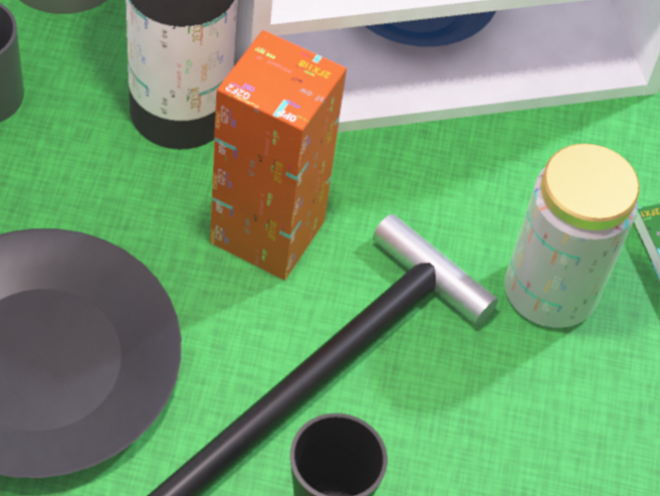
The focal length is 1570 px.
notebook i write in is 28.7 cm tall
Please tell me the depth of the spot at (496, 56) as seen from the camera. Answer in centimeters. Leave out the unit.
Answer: 139.6
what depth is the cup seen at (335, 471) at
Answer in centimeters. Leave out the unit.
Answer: 115.2
